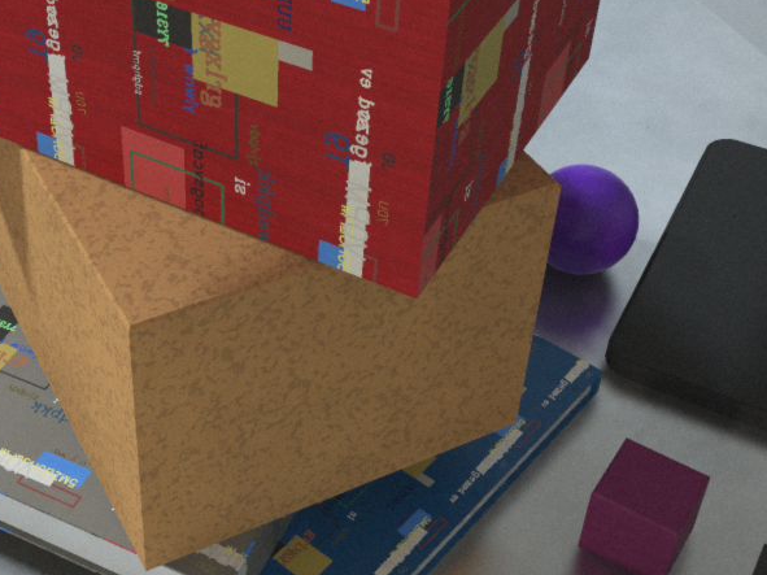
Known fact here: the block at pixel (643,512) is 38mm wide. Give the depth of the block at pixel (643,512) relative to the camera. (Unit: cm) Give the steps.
Actual span = 3.8 cm, as given
Endpoints: (596, 488), (689, 534)
Span in the image = √((689 - 596)² + (534 - 488)²) = 104 px
Focal length ≈ 1370 px
Depth = focal length × actual span / span in the image = 1370 × 3.8 / 104 = 50.1 cm
